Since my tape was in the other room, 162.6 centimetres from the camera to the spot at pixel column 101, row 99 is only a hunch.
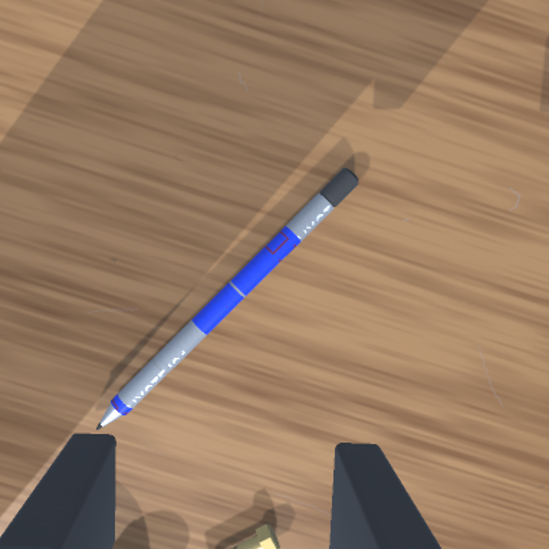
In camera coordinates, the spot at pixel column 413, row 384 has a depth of 22 centimetres.
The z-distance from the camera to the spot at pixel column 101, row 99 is 20 centimetres.
